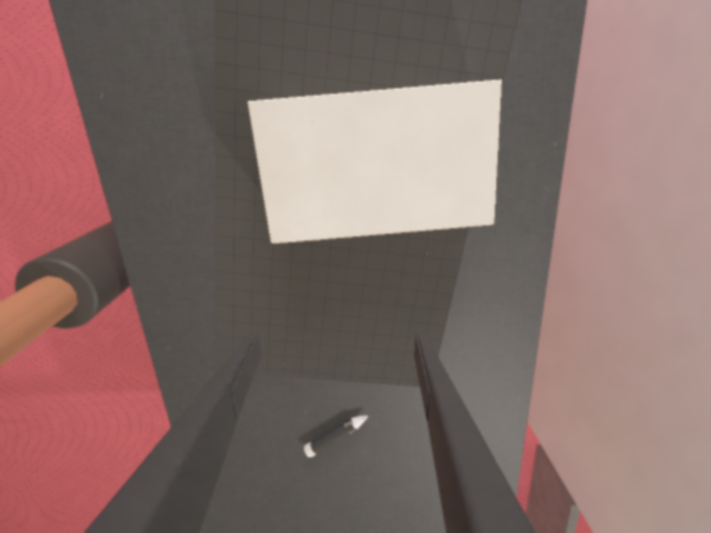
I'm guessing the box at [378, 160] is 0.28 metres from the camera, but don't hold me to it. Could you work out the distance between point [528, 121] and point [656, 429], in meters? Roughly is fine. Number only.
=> 0.66
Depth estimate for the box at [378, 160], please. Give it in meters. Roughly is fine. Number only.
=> 0.35
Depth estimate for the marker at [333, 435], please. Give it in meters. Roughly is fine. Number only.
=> 0.55
